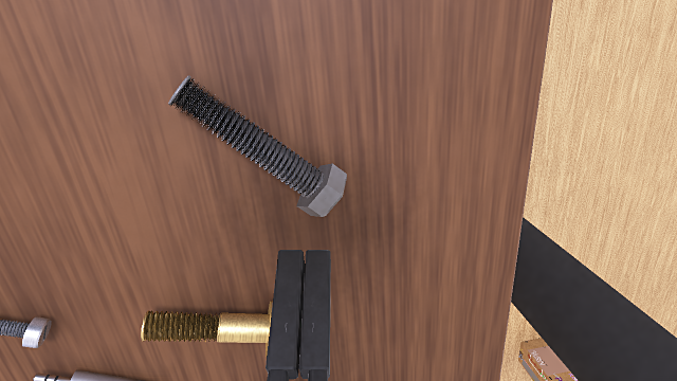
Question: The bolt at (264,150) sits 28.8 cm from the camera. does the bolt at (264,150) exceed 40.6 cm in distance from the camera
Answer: Nope.

